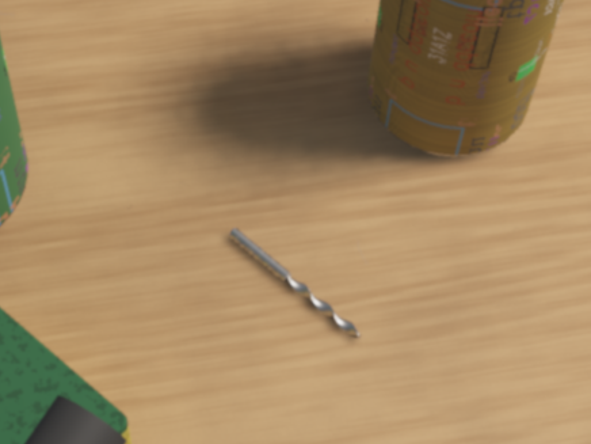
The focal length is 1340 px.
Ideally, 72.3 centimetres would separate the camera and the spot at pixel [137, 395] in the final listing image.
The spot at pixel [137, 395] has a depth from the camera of 47.7 centimetres.
